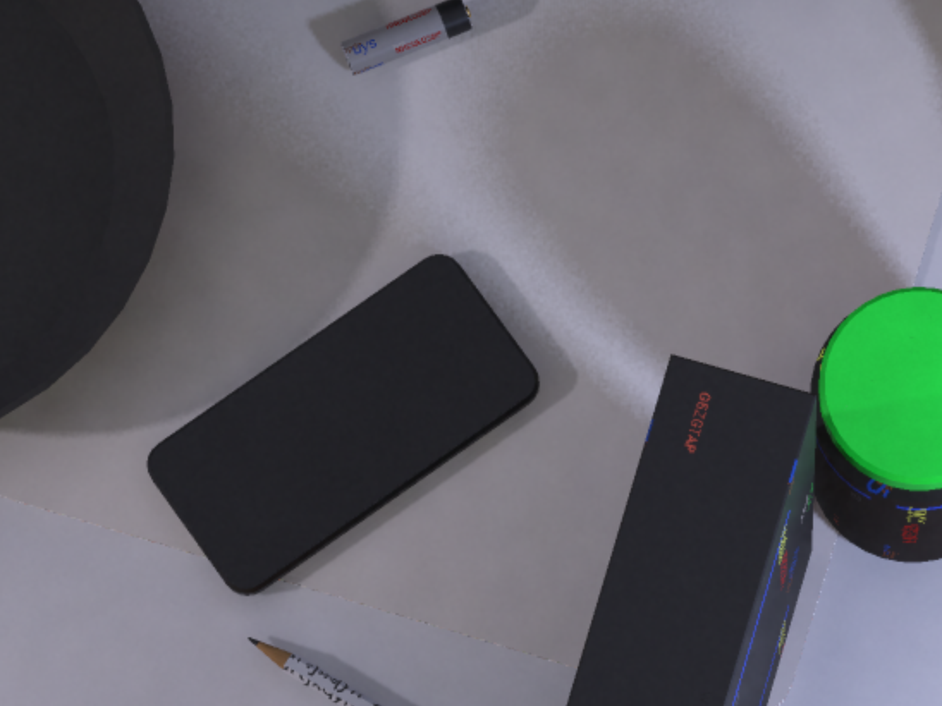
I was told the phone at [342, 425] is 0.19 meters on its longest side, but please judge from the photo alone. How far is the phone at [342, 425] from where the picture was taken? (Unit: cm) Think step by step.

Actual size ~ 14.4 cm
Opposite edges: (190, 531), (497, 316)
Size in pixels = sqrt((497 - 190)**2 + (531 - 316)**2) = 375 px
Focal length ~ 6160 px
Depth = focal length * actual size / size in pixels = 6160 * 14.4 / 375 = 236.5 cm
